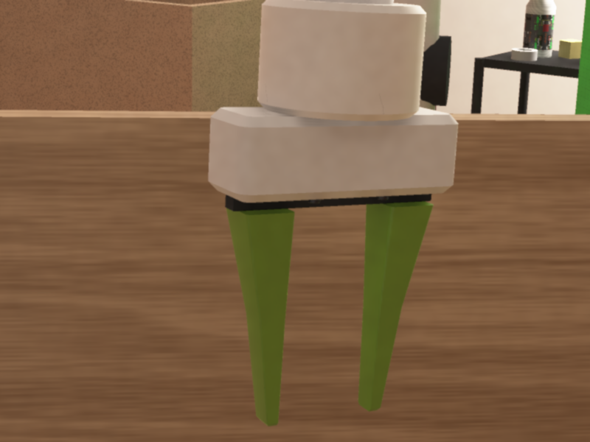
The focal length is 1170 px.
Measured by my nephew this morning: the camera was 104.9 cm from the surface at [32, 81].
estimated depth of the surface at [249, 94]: 102.4 cm
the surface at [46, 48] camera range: 103.2 cm
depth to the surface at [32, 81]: 104.9 cm
